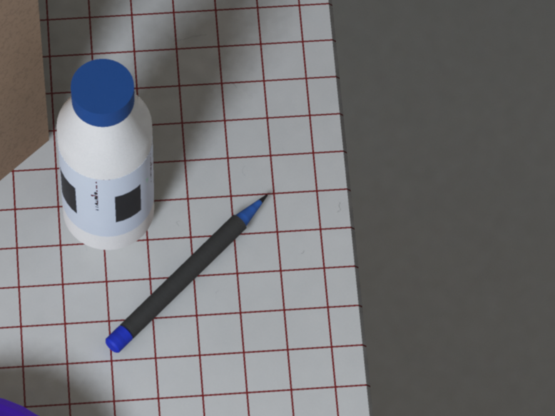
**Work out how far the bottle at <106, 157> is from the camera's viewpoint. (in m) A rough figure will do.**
1.7 meters

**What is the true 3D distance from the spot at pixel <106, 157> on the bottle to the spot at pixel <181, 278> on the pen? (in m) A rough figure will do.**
0.1 meters

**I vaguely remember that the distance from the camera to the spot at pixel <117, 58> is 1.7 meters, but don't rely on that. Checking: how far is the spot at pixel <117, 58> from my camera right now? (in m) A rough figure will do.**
1.8 meters

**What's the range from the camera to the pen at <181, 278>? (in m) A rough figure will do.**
1.8 meters

